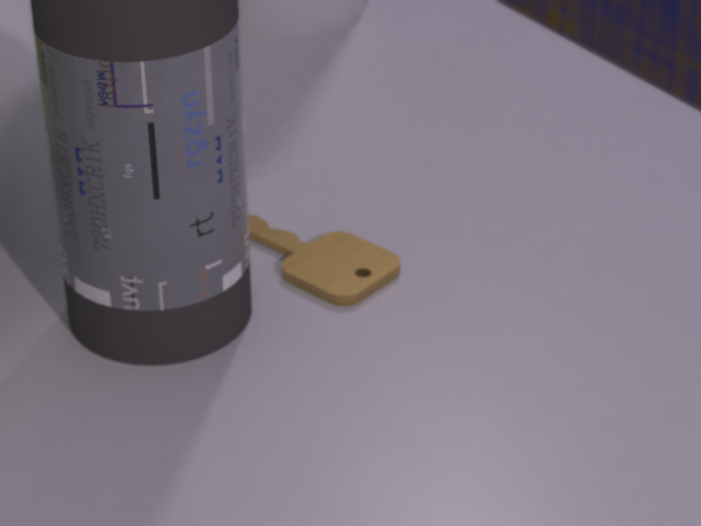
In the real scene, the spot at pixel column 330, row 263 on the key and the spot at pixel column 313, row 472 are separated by 7.3 centimetres, point to point.
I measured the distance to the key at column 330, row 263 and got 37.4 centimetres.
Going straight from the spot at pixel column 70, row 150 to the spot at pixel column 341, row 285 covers 7.5 centimetres.
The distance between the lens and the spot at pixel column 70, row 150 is 32.3 centimetres.
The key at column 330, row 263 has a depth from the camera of 37.4 centimetres.
